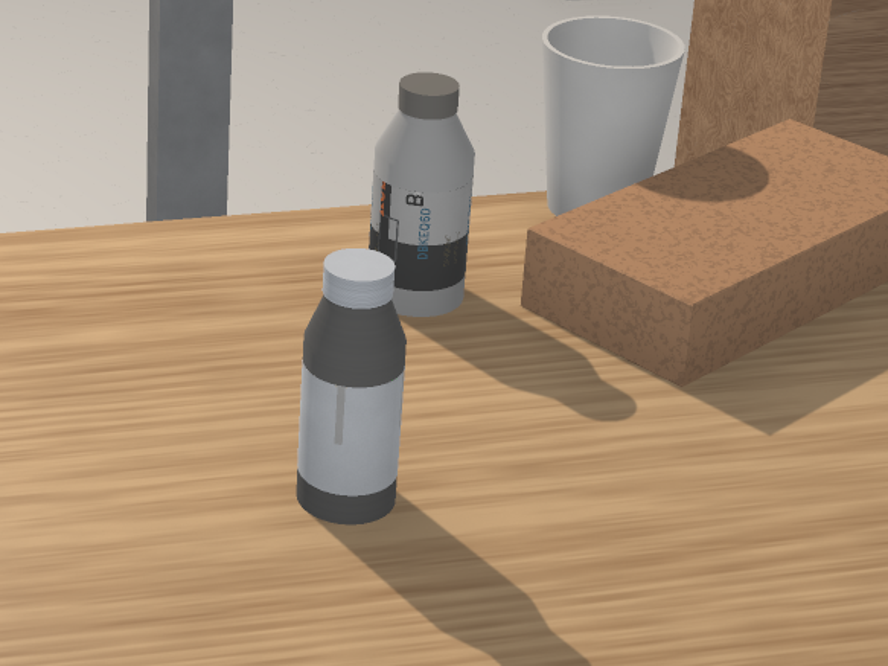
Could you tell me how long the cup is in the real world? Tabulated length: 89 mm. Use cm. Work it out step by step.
Physical span ≈ 8.9 cm (from the question)
No estimate is needed, so the answer is 8.9 cm.
